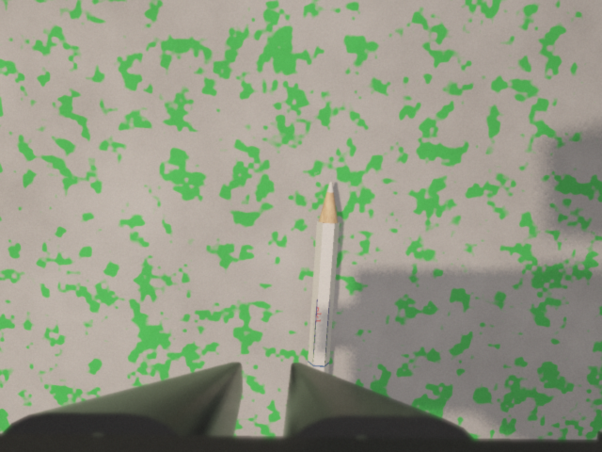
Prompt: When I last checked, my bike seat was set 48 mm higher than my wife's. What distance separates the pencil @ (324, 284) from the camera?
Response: Close to 203 mm.

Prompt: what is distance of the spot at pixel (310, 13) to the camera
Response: Its depth is about 195 mm.

